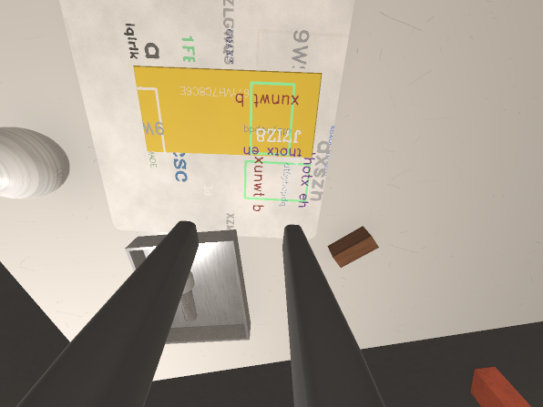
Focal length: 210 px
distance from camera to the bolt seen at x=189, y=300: 261 mm
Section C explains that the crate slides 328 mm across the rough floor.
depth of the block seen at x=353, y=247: 236 mm
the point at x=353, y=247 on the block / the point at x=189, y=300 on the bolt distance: 206 mm
